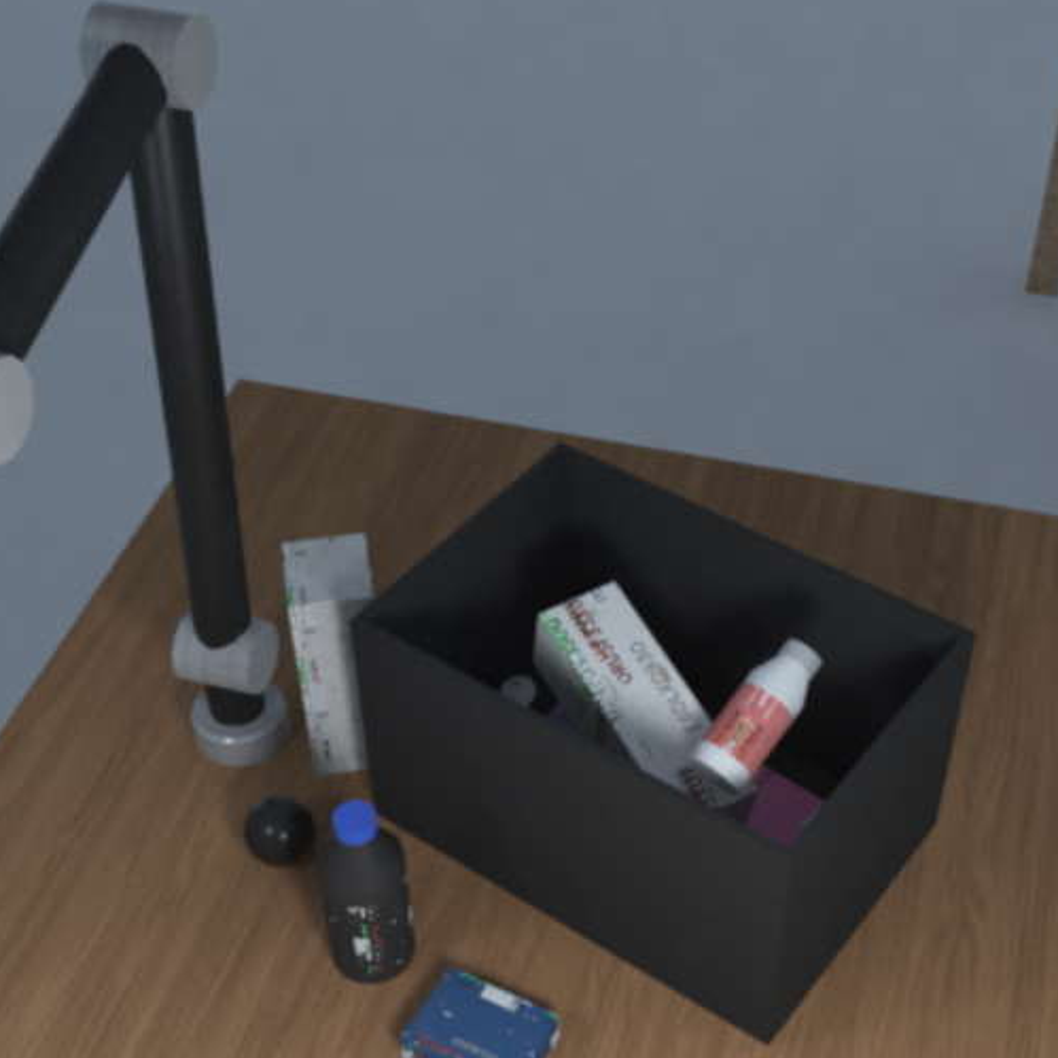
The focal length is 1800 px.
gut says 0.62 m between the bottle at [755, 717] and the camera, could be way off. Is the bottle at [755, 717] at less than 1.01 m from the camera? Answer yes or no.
no

